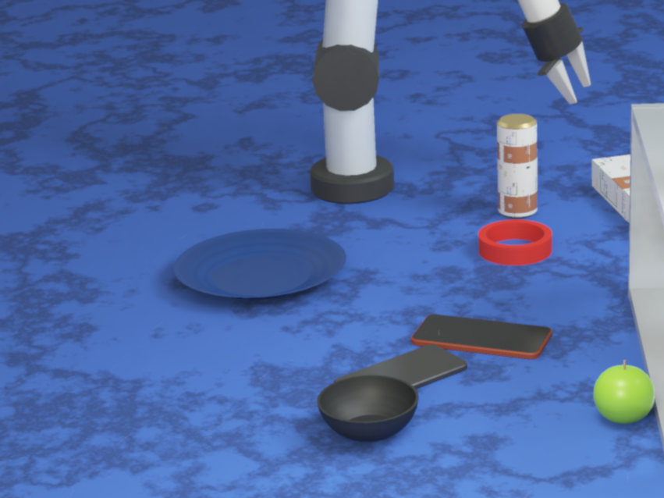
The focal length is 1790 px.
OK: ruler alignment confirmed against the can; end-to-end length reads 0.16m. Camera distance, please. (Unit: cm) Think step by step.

Actual size ≈ 16.0 cm, as given
Edge pixels: (516, 114), (517, 218)
Apparent size = √((517 - 516)² + (218 - 114)²) = 104 px
Distance from the camera = focal length × actual size / apparent size = 1790 × 16.0 / 104 = 275.4 cm
